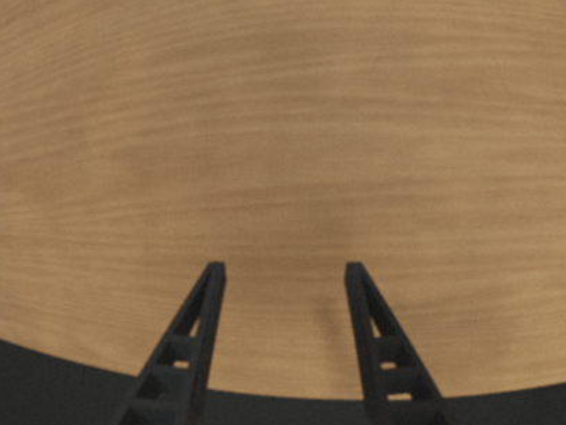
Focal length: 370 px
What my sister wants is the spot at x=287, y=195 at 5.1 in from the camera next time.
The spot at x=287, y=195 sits 6.8 in from the camera.
